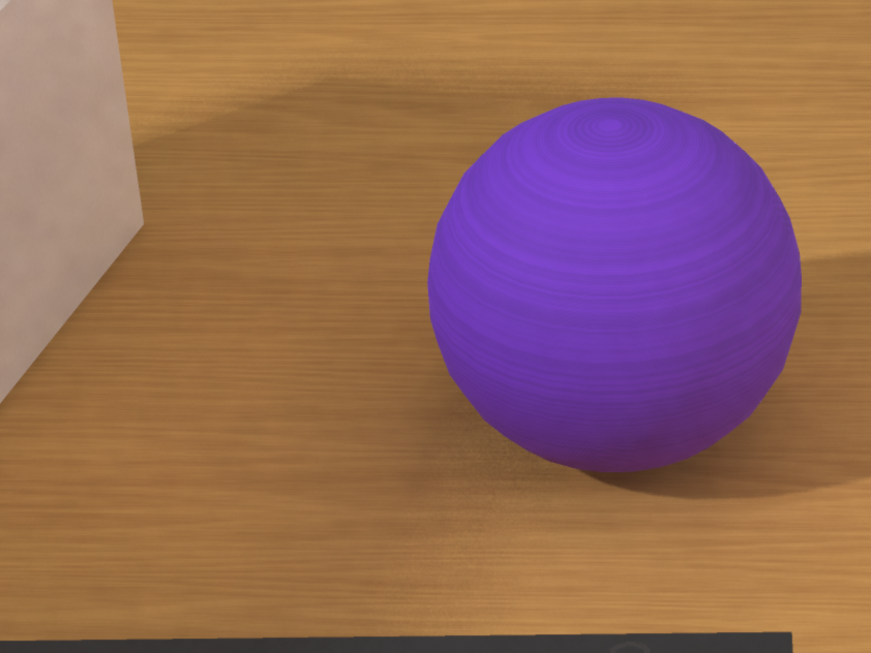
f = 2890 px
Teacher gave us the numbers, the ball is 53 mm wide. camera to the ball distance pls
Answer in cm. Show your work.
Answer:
Actual span: about 5.3 cm (as stated)
Endpoints: (427, 285), (801, 285)
Apparent span = 801 - 427 = 374 px
Depth = focal length * actual span / apparent span = 2890 * 5.3 / 374 = 41.0 cm
